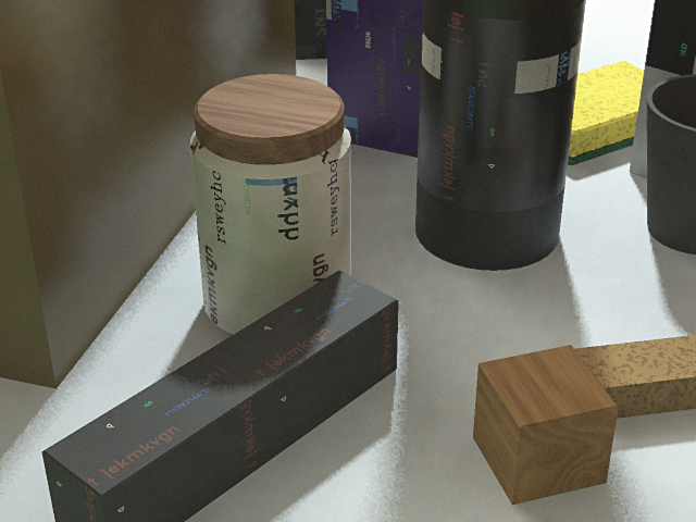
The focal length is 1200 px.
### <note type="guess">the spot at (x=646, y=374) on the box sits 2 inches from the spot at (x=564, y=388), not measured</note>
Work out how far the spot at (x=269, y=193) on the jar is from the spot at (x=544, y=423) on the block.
6.8 inches

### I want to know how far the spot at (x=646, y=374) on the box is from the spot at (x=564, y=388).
2.7 inches

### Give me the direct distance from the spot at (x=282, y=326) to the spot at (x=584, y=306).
7.4 inches

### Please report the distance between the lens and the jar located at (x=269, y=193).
22.9 inches

